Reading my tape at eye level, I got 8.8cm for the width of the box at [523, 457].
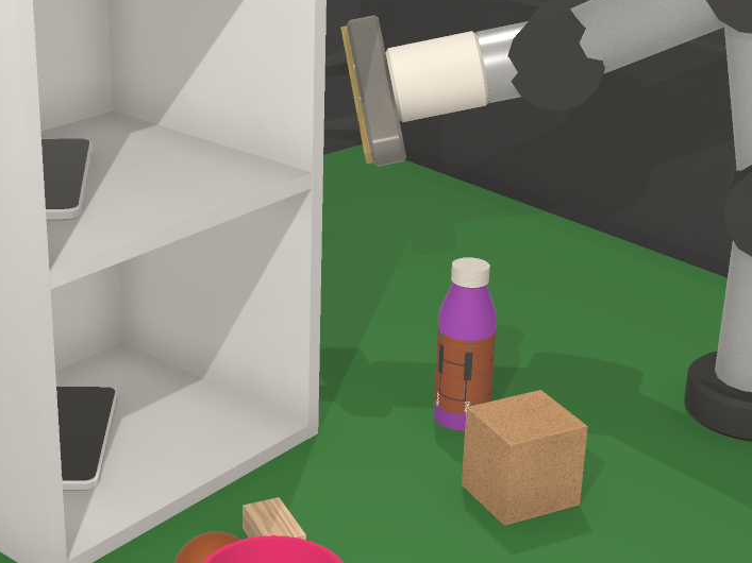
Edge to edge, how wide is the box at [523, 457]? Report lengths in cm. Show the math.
Real size = 8.8 cm (given)
Answer: 8.8 cm
